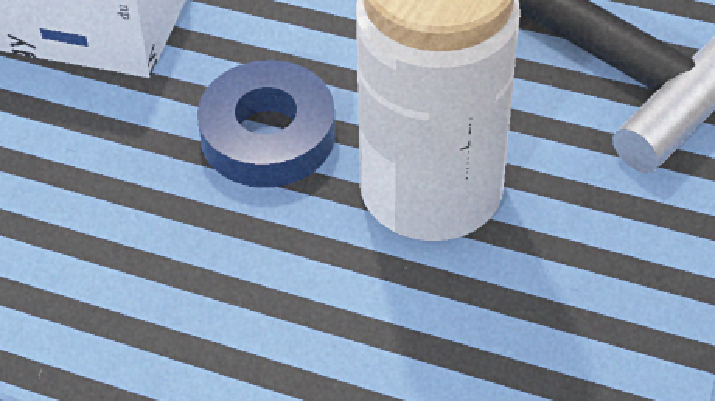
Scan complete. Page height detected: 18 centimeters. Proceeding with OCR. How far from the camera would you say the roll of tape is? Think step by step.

Actual size ≈ 6.9 cm
Edge pixels: (199, 124), (334, 124)
Size in pixels = 334 − 199 = 135 px
Focal length ≈ 1470 px
Depth = focal length × actual size / size in pixels = 1470 × 6.9 / 135 = 75.1 cm
